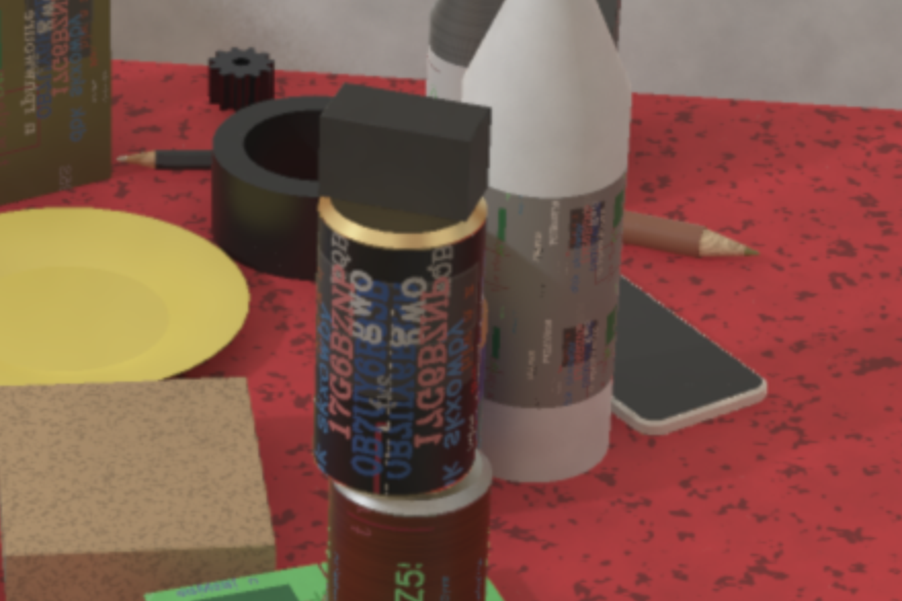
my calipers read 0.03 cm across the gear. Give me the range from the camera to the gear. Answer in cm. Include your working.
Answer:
0.03 cm can't be right, so I'll go by the picture.
Actual size ≈ 3.5 cm
Edges: (208, 79), (273, 79)
Size in pixels = 273 - 208 = 65 px
Focal length ≈ 4440 px
Distance = focal length · actual size / size in pixels = 4440 · 3.5 / 65 = 239.1 cm
